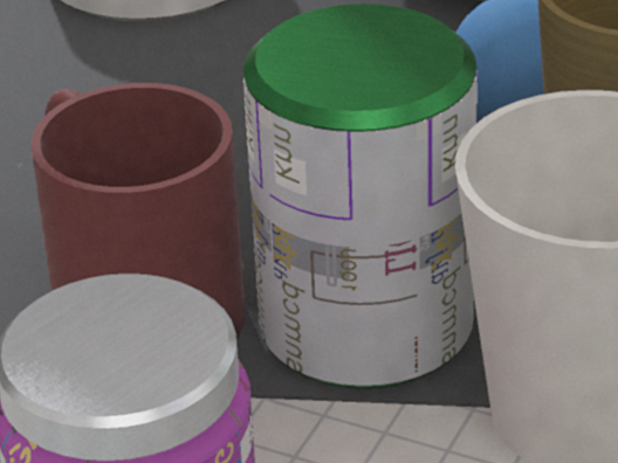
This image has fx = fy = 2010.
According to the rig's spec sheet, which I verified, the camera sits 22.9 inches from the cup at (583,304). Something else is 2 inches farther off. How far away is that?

24.9 inches

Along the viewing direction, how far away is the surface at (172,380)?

20.5 inches

